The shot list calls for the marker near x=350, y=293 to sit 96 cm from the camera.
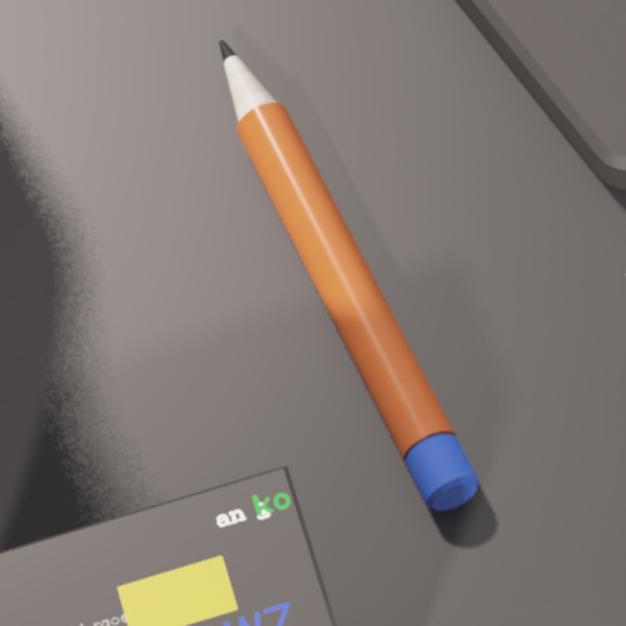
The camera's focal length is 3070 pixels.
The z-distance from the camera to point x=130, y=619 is 53.5 cm.
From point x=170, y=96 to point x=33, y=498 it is 9.8 cm.
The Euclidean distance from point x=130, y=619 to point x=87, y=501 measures 9.2 cm.
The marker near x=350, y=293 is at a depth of 62.7 cm.
